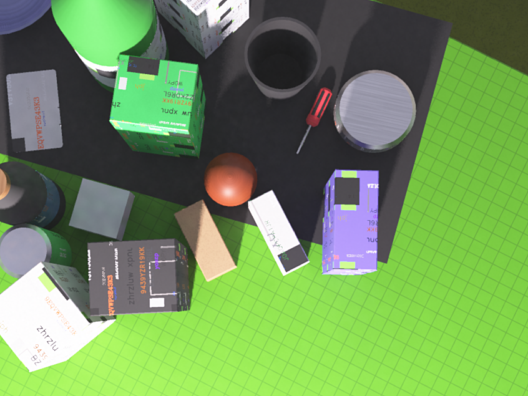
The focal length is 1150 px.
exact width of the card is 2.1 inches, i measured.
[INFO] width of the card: 2.1 inches
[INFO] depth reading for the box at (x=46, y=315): 39.9 inches
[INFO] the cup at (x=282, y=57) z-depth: 48.6 inches
